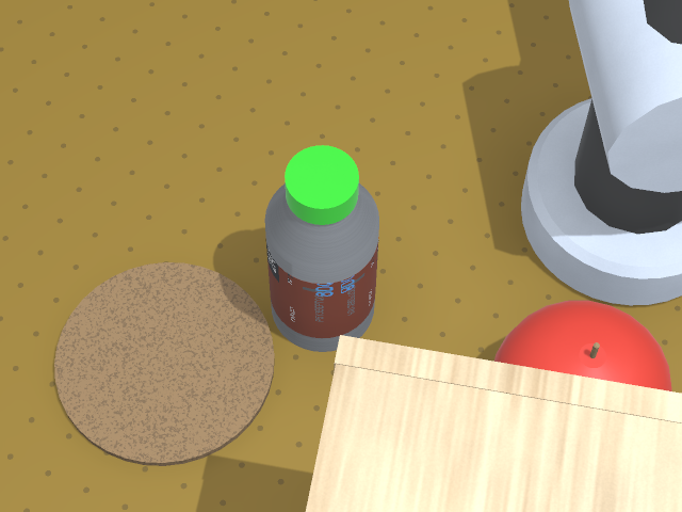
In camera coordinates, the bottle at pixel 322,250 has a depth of 62.3 centimeters.
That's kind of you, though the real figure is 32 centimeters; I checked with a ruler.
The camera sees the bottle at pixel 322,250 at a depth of 32 centimeters.
